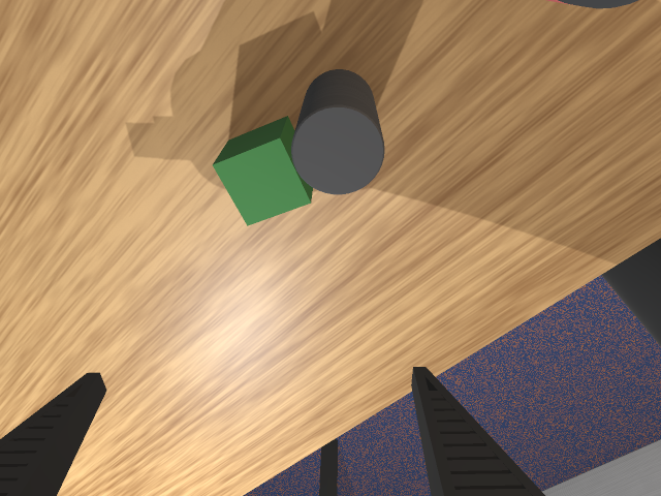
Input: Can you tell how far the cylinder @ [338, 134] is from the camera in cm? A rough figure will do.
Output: Roughly 18 centimetres from the viewpoint.
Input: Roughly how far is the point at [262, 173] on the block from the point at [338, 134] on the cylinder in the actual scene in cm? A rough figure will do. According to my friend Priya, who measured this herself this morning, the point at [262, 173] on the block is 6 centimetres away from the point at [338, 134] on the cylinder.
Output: Straight line: 6 centimetres.
